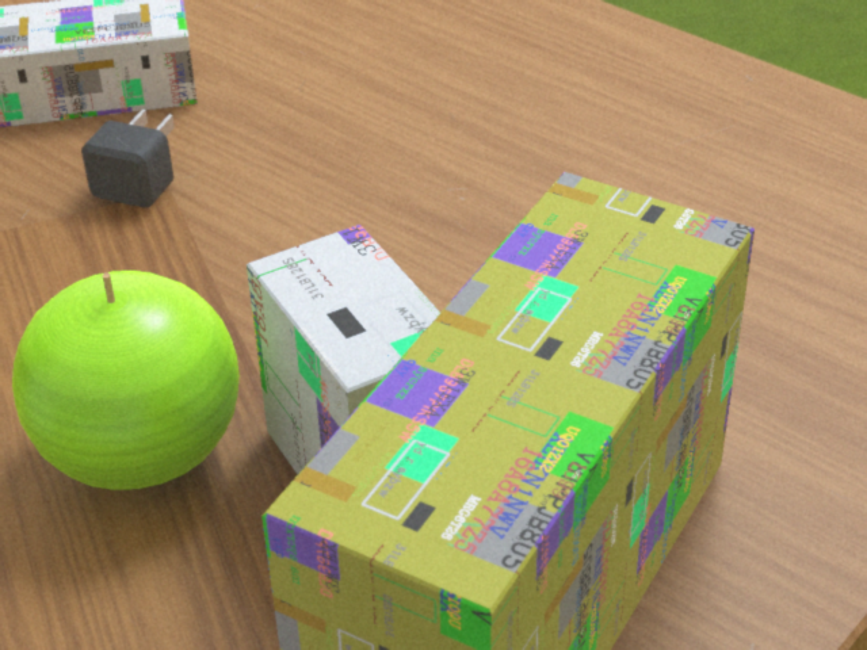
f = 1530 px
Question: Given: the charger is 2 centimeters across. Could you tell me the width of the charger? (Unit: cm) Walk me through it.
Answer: Real size ≈ 2.0 cm (as stated)
There's nothing to calculate: the width is 2.0 cm.
